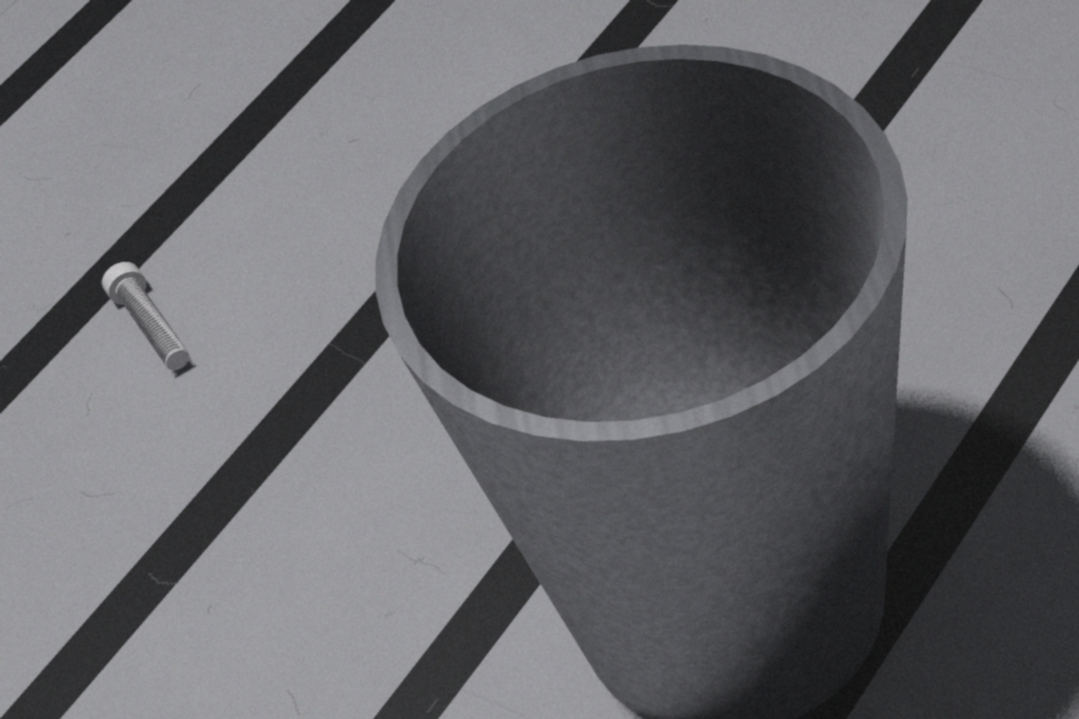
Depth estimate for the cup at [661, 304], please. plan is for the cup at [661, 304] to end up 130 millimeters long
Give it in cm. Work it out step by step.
Physical size ≈ 10.3 cm
Edge pixels: (614, 696), (653, 46)
Size in the image = √((653 − 614)² + (696 − 46)²) = 651 px
Focal length ≈ 2190 px
Distance = focal length × physical size / size in the image = 2190 × 10.3 / 651 = 34.6 cm
